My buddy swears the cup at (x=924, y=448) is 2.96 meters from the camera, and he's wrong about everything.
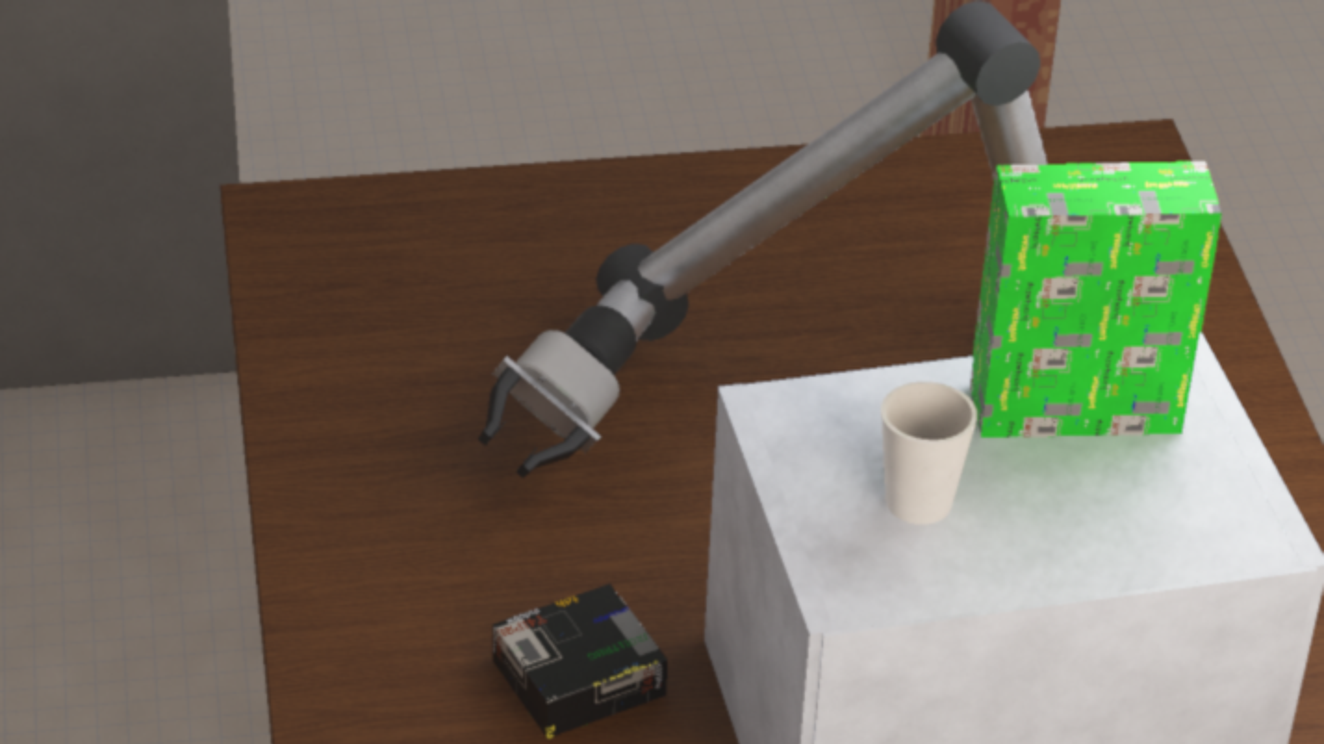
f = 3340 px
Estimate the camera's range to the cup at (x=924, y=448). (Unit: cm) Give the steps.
Physical span ≈ 9.9 cm
Edge pixels: (899, 517), (937, 383)
Span in the image = sqrt((937 - 899)^2 + (517 - 383)^2) = 139 px
Distance from the camera = focal length * physical span / span in the image = 3340 * 9.9 / 139 = 237.9 cm
